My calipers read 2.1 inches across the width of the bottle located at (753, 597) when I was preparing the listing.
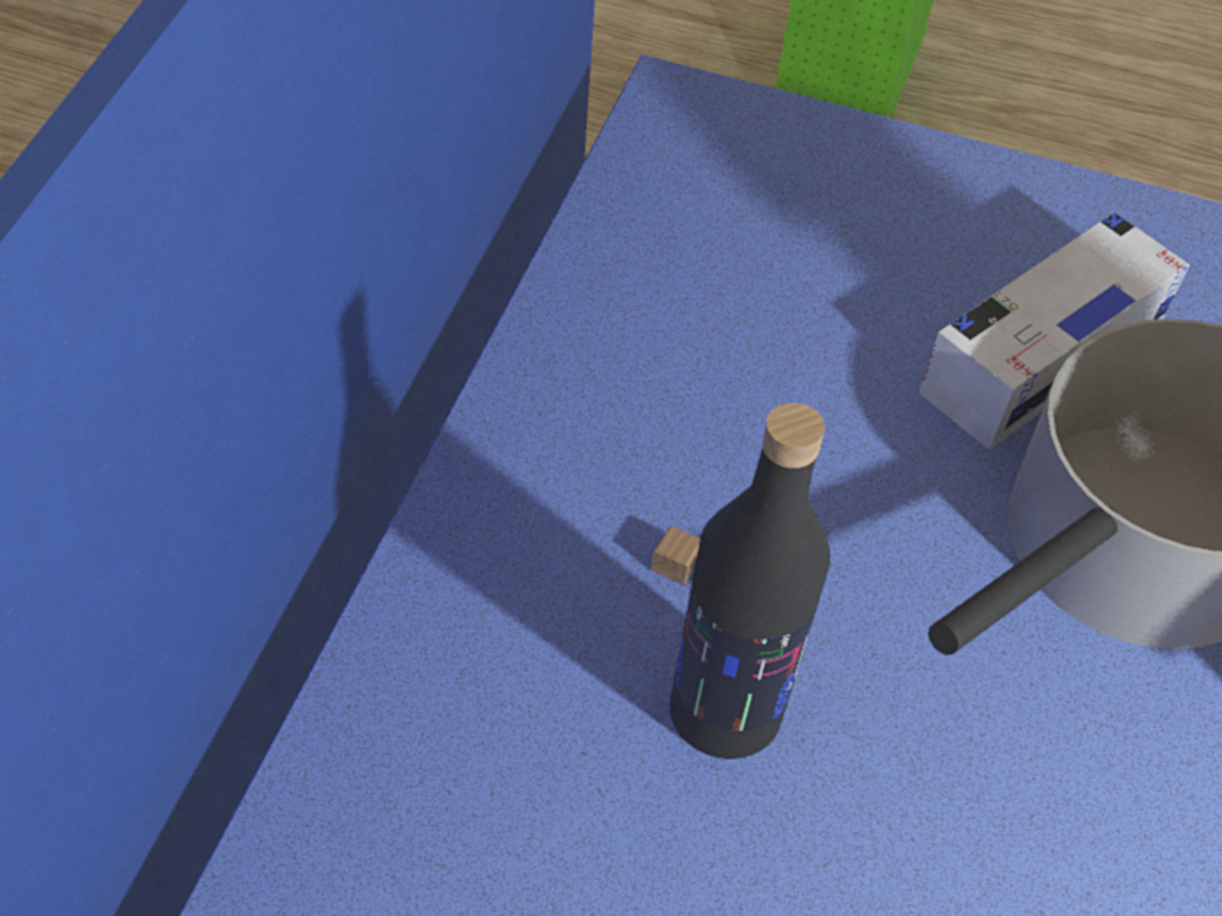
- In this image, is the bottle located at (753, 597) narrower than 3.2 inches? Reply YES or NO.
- YES.
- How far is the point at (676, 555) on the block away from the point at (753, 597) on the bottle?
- It comes to 6.2 inches.
